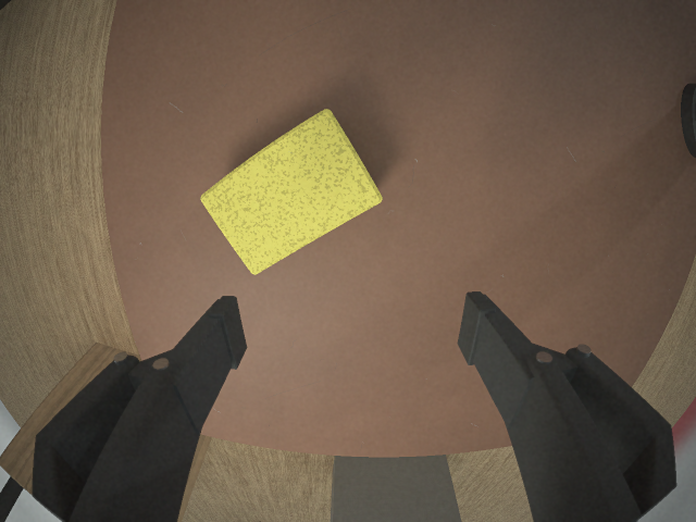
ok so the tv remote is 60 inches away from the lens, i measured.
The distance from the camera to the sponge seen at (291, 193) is 6.2 inches.
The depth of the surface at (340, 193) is 6.2 inches.
